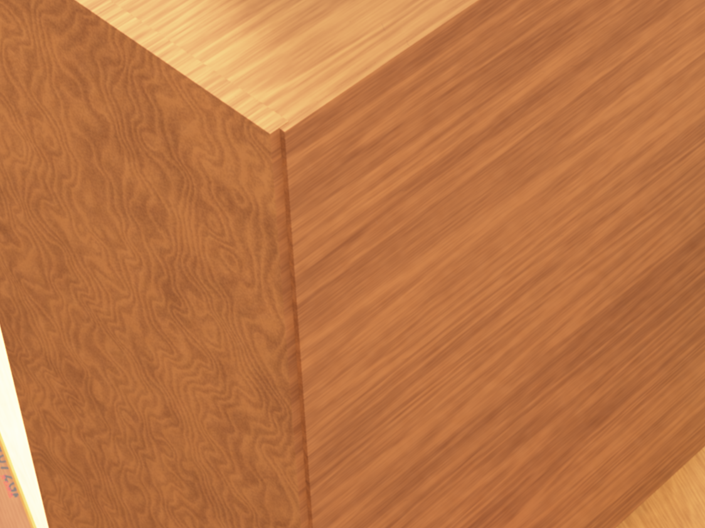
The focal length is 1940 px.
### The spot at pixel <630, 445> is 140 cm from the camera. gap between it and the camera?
140 cm

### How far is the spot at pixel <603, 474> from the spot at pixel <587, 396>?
11.6 cm

